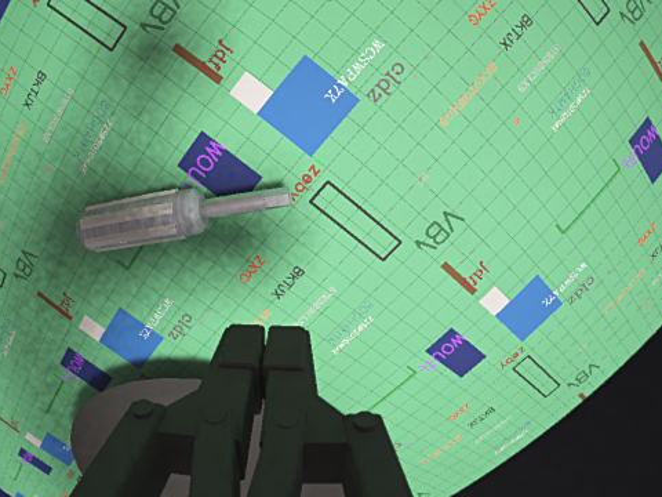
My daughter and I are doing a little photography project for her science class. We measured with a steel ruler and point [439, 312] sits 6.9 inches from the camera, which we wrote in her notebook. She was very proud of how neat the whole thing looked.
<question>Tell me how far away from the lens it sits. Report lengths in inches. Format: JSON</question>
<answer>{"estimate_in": 6.9}</answer>
